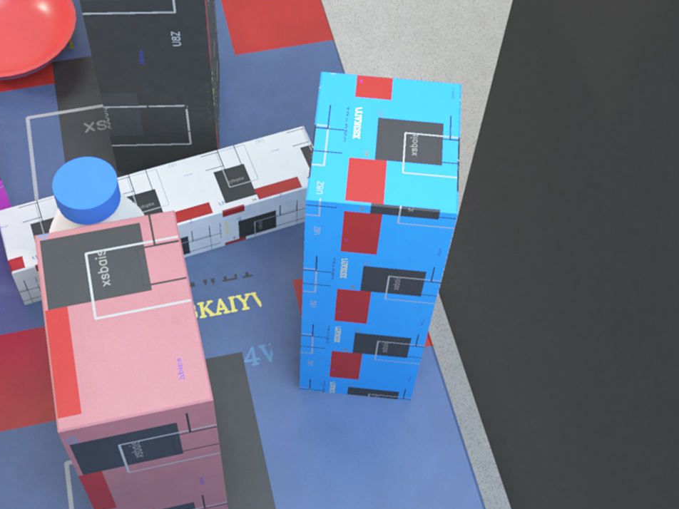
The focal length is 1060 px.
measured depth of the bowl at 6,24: 72 cm
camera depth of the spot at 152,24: 56 cm
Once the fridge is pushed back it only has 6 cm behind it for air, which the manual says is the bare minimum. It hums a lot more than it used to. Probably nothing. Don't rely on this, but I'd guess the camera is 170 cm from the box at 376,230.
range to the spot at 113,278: 45 cm
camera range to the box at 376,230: 45 cm
